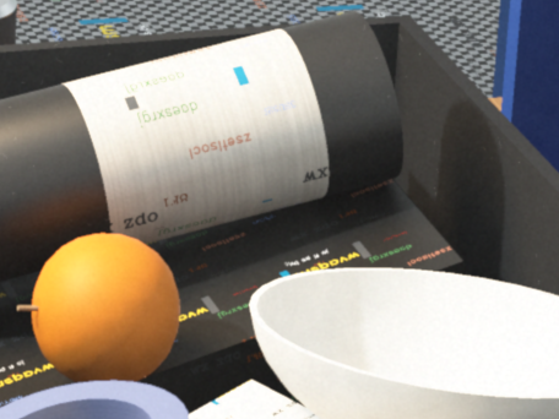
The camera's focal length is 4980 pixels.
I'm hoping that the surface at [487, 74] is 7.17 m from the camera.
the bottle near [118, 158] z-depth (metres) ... 2.47
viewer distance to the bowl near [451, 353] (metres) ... 2.39
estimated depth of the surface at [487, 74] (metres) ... 5.52
